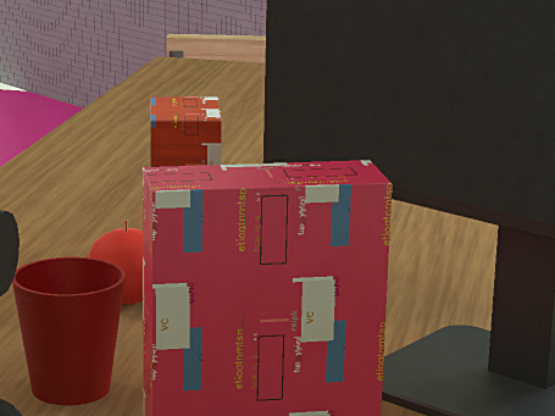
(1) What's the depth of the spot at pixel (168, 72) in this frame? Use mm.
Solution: 2363 millimetres
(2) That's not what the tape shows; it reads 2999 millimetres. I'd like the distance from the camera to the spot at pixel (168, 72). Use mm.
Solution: 2999 millimetres
